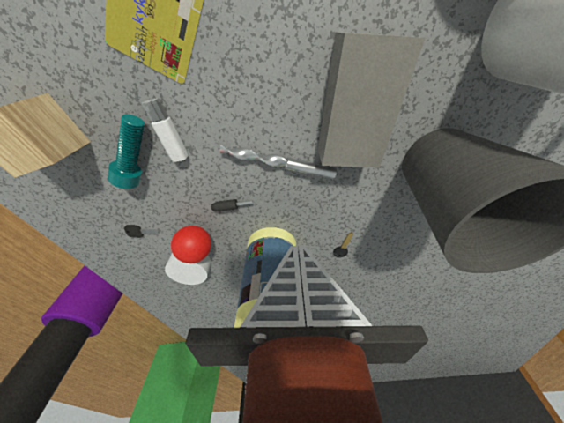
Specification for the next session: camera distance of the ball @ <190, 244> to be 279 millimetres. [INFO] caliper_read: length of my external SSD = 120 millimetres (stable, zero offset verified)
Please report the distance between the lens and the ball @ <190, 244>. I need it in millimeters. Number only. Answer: 235
